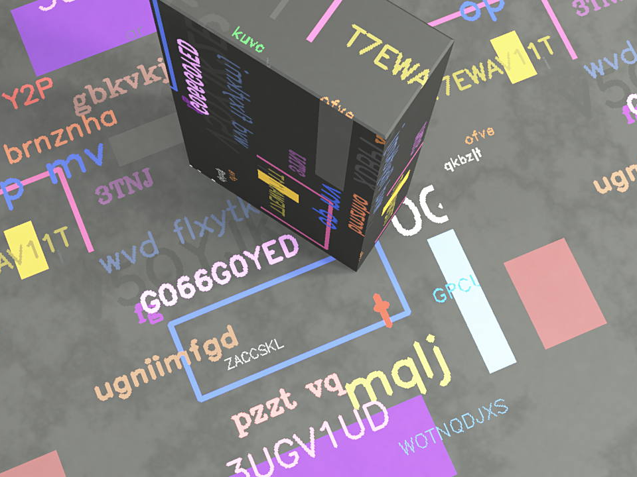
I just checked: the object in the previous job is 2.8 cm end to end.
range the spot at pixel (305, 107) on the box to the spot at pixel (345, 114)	2 cm.
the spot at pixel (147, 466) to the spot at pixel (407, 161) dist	17.1 cm.
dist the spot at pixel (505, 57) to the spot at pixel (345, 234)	13.5 cm.
